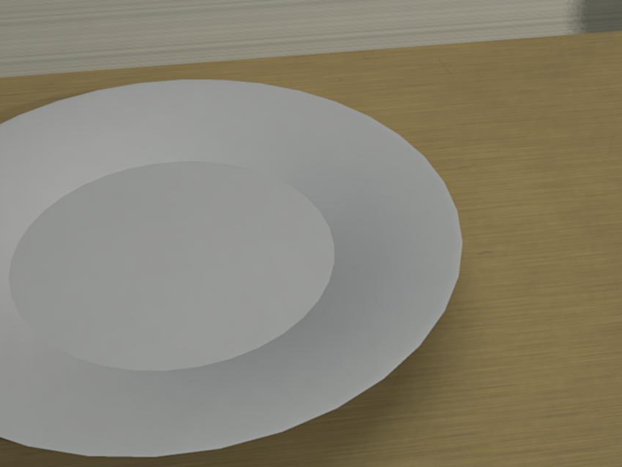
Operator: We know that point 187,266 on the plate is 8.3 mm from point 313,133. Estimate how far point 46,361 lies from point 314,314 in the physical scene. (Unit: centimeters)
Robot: Approx. 8.4 cm
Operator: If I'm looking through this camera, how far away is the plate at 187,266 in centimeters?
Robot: Approx. 33.1 cm
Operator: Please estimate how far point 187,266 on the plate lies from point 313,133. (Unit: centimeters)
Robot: Roughly 8.3 cm. The 8.3 mm figure must have the wrong number or unit.
